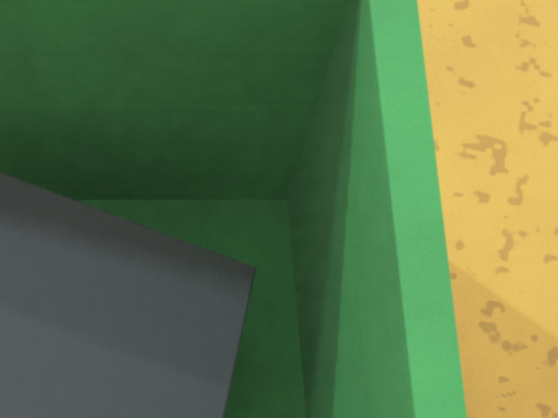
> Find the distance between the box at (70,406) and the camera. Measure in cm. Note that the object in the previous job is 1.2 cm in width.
59
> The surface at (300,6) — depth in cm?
59.6
